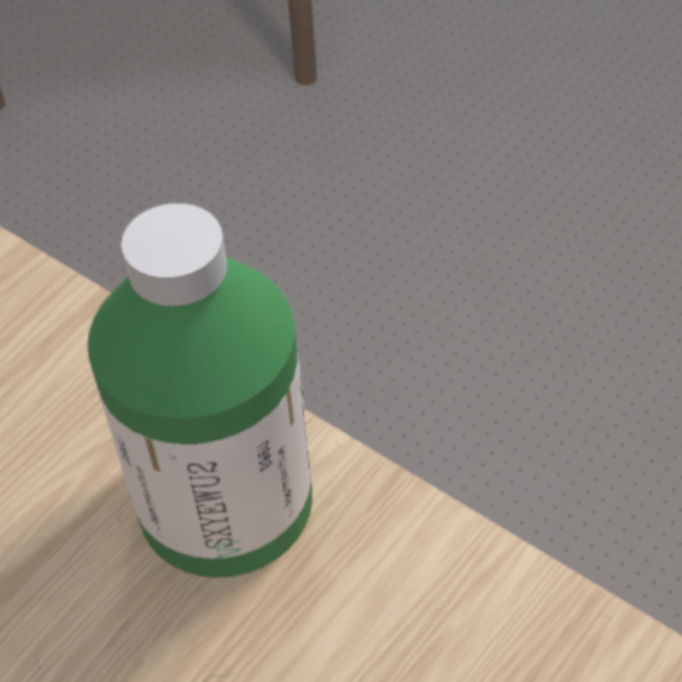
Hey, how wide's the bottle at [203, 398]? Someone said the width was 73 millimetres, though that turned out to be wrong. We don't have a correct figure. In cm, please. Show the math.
Distance ≈ 43.0 cm
Edges: (107, 418), (298, 361)
Apparent span = √((298 - 107)² + (418 - 361)²) = 199 px
Focal length ≈ 1330 px
Real span = distance × apparent span / focal length = 43.0 × 199 / 1330 = 6.4 cm
